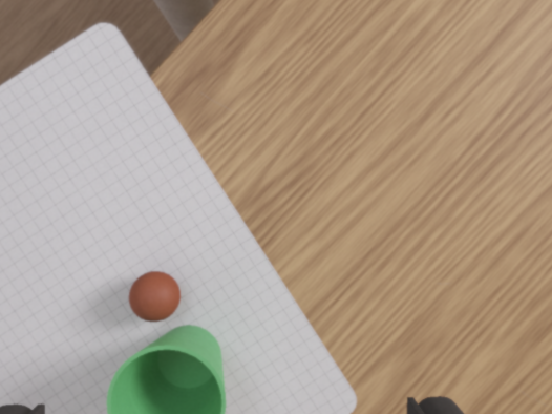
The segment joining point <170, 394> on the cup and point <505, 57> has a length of 41.9 cm.
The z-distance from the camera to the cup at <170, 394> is 43.4 cm.
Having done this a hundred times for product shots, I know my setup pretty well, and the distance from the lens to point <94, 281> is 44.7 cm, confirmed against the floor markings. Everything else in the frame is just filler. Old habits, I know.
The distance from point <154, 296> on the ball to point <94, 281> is 7.5 cm.
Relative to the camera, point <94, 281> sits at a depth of 44.7 cm.
